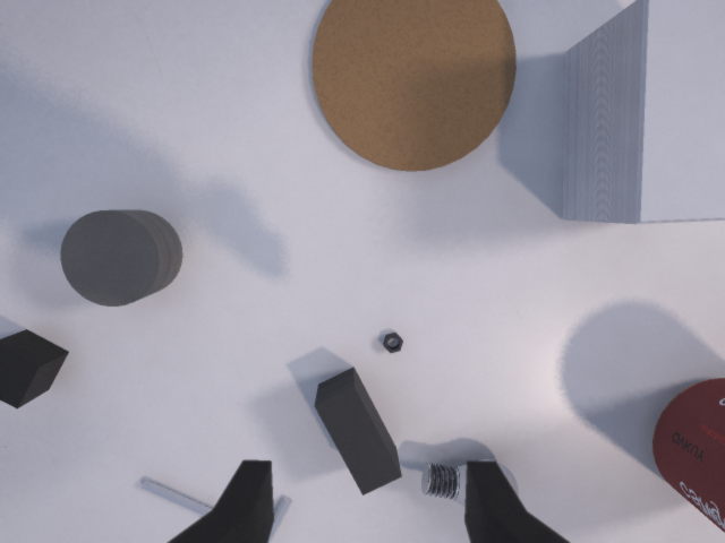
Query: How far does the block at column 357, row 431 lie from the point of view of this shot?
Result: approx. 239 mm
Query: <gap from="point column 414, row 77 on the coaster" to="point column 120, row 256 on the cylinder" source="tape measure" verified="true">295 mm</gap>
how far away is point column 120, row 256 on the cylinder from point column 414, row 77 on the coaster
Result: 295 mm
